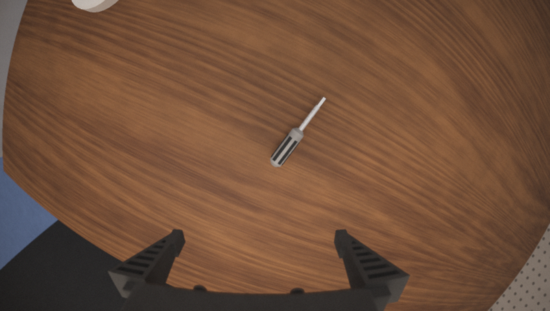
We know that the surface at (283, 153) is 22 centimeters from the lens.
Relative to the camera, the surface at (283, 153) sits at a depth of 22 centimeters.
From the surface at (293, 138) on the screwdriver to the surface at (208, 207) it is 12.1 centimeters.
